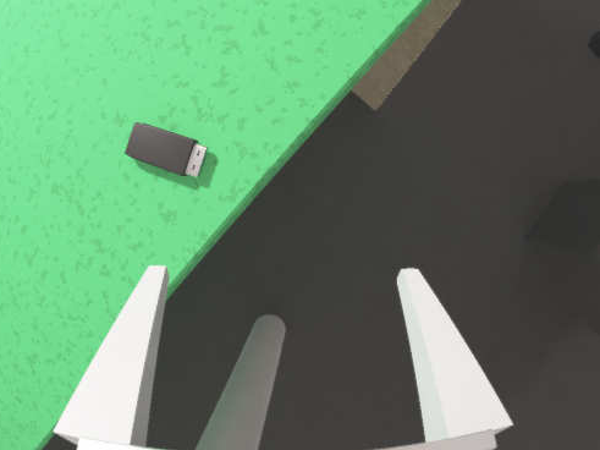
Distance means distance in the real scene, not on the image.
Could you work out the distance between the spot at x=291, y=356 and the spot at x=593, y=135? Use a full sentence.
Between the spot at x=291, y=356 and the spot at x=593, y=135, the distance is 1.184 m.

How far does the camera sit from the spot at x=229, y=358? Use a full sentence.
The camera is separated from the spot at x=229, y=358 by 1.044 m.

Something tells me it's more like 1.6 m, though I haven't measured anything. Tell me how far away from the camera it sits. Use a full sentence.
Relative to the camera, the spot at x=229, y=358 sits at a depth of 1.044 m.

